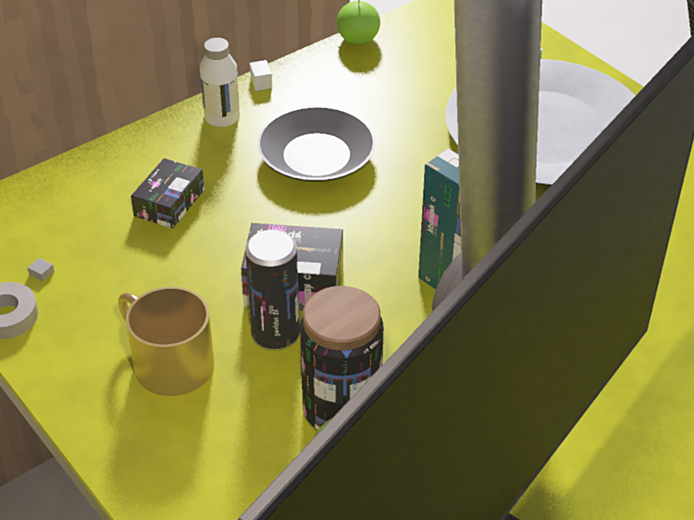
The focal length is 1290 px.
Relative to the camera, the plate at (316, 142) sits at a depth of 164.2 cm.
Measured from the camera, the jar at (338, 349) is 121.4 cm away.
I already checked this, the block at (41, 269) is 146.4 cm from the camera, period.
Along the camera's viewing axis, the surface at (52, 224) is 153.6 cm out.
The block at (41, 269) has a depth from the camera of 146.4 cm.
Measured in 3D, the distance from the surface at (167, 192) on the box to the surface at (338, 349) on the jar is 40.8 cm.
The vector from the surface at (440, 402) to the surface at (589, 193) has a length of 19.1 cm.
